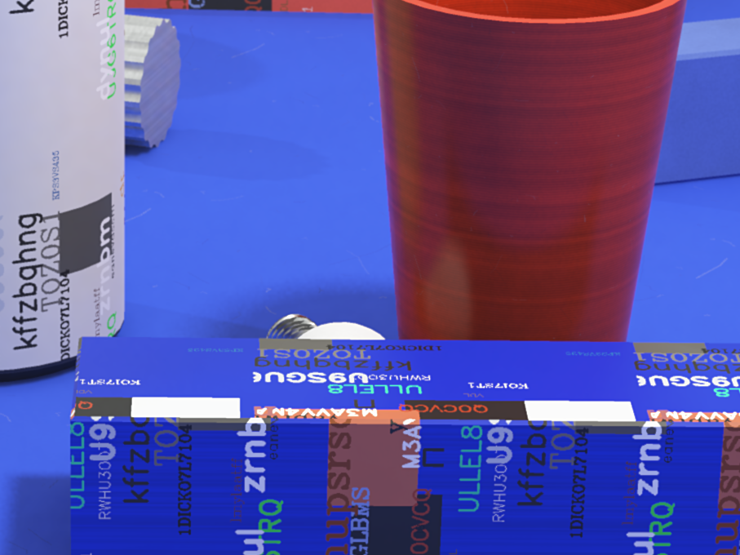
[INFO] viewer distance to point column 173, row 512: 696 mm
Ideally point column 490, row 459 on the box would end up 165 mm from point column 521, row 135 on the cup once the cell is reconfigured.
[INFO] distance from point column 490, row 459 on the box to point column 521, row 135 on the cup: 84 mm
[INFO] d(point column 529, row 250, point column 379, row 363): 54 mm
